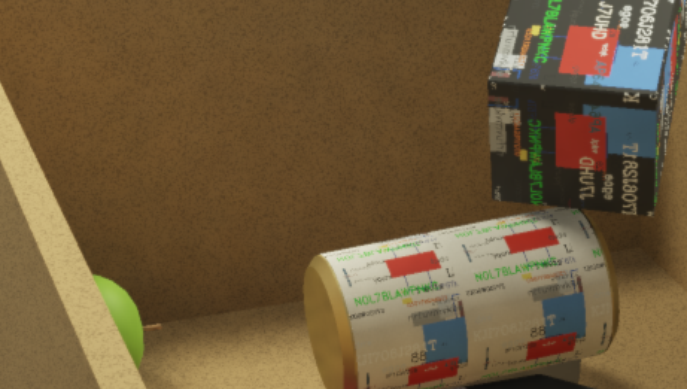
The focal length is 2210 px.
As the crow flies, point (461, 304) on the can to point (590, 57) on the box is 11.5 cm.
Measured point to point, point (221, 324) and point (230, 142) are 10 cm apart.
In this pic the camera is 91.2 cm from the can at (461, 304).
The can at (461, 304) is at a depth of 91.2 cm.
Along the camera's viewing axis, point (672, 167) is 119.1 cm out.
